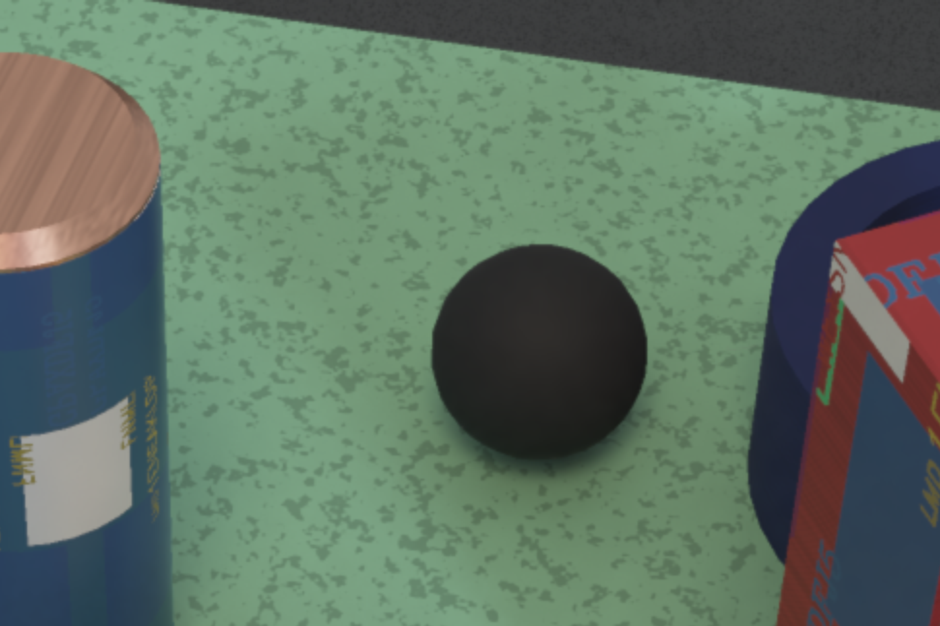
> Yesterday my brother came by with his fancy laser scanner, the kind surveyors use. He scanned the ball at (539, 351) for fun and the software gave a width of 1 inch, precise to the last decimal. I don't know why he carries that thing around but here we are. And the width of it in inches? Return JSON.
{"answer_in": 1}
